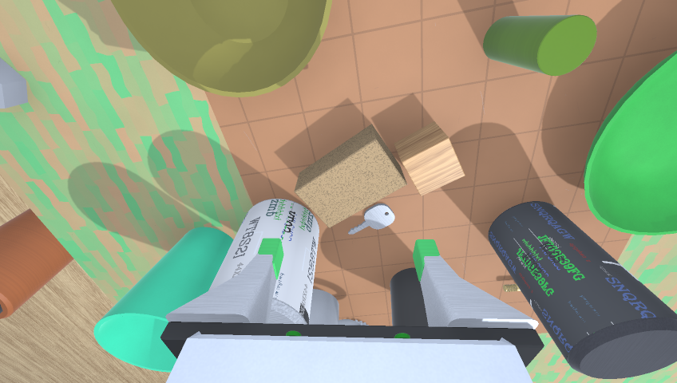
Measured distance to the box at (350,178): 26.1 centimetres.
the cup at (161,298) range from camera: 25 centimetres.
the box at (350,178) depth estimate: 26.1 centimetres.
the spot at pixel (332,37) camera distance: 23.4 centimetres.
